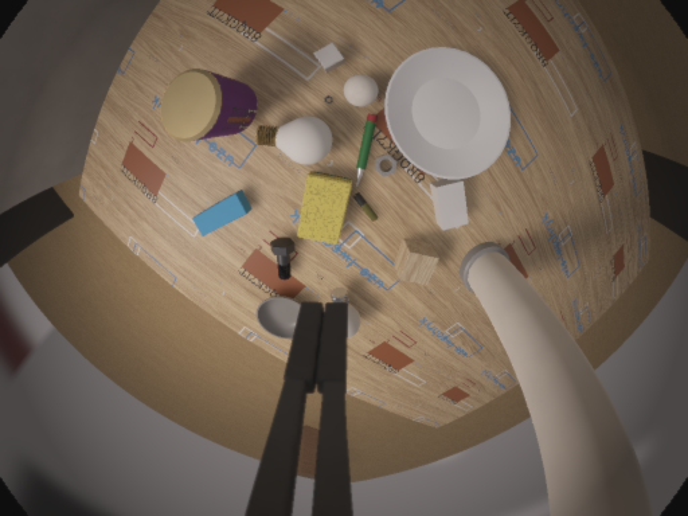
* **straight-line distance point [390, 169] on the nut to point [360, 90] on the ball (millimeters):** 107
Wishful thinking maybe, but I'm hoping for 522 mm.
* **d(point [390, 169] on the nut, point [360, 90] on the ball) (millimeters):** 107
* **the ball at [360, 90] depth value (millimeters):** 232
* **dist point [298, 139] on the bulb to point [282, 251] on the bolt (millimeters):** 155
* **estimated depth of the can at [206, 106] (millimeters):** 177
